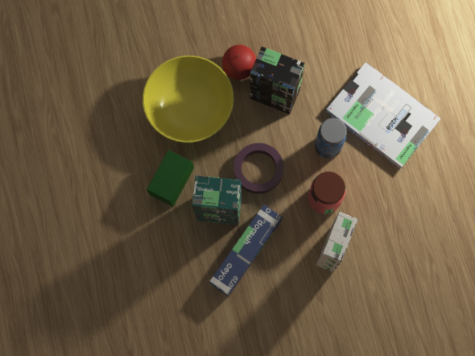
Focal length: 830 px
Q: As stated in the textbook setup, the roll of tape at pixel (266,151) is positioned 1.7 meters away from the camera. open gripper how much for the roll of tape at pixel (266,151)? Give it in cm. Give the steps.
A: Depth = 170.0 cm, as given
Endpoints: (233, 168), (282, 168)
Size in the image = 282 - 233 = 49 px
Real size = depth * size in the image / focal length = 170.0 * 49 / 830 = 10.0 cm
